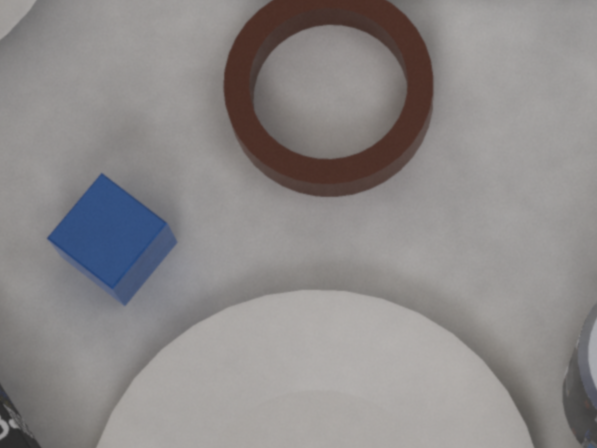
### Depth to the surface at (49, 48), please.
Depth: 983 mm.

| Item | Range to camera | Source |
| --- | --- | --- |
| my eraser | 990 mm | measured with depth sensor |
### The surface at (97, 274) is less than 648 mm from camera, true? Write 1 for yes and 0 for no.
0

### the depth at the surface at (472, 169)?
Maybe 954 mm.

